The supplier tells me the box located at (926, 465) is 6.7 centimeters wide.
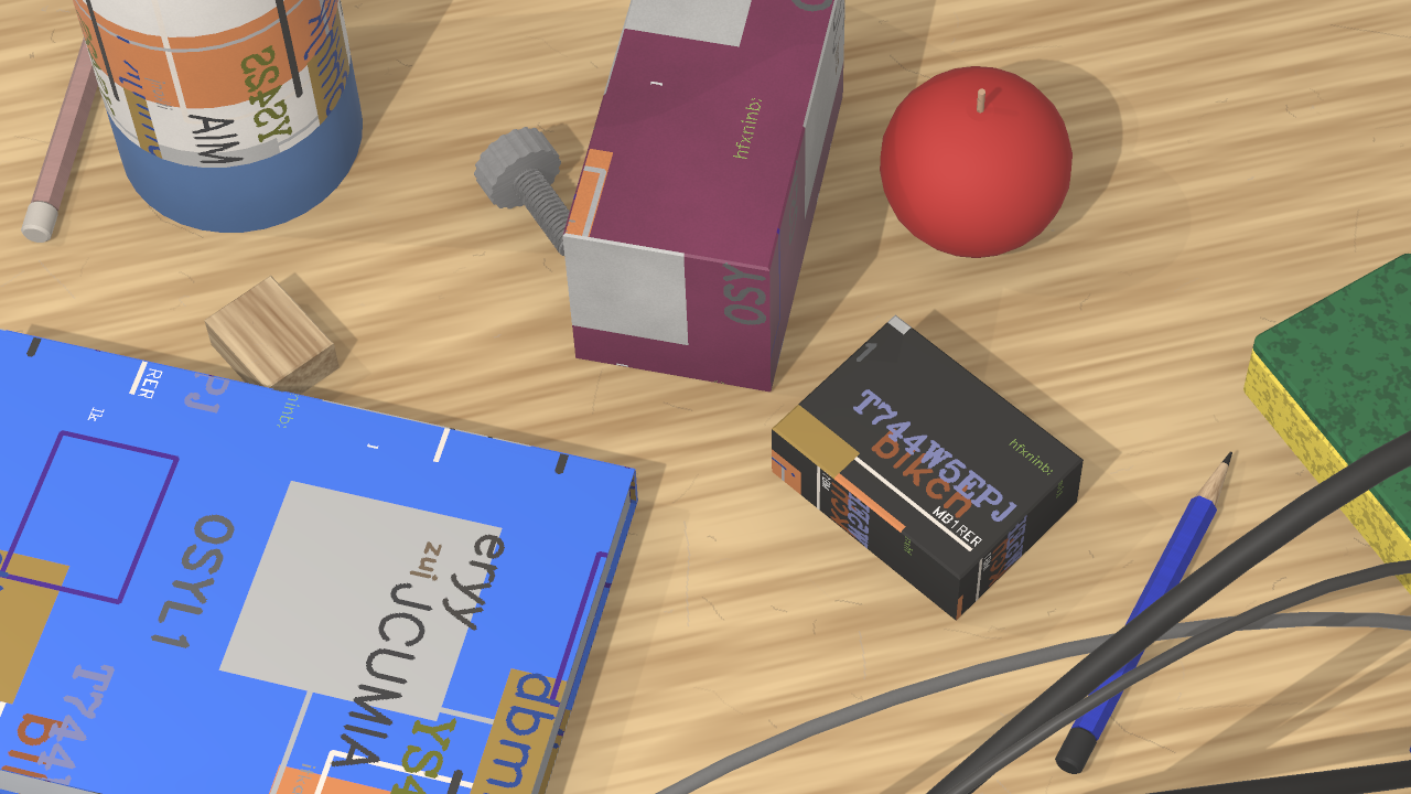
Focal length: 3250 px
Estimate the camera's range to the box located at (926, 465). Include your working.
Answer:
Real span = 6.7 cm (as stated)
Endpoints: (824, 381), (1028, 547)
Span in pixels = √((1028 − 824)² + (547 − 381)²) = 263 px
Depth = focal length × real span / span in pixels = 3250 × 6.7 / 263 = 82.8 cm
